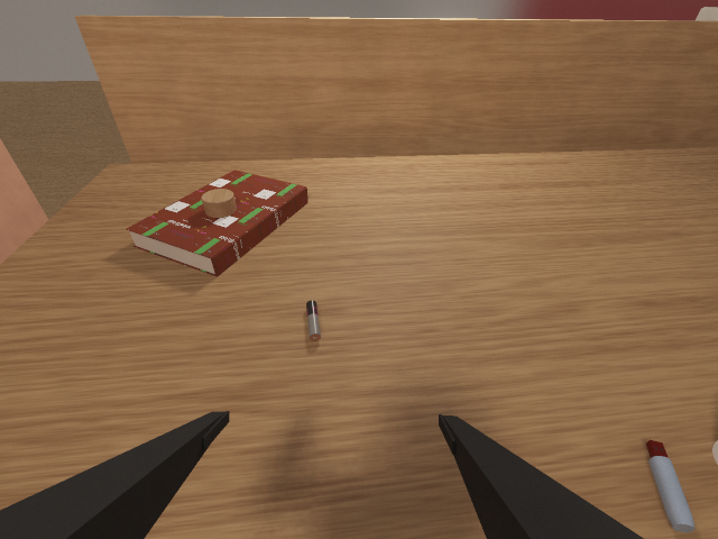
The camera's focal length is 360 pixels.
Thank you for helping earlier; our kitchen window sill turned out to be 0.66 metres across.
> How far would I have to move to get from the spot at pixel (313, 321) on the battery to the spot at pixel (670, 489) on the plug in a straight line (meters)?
0.274 metres
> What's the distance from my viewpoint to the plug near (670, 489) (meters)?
0.225 metres
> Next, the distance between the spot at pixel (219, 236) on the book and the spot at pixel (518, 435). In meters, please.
0.352 metres
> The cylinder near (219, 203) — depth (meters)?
0.433 metres
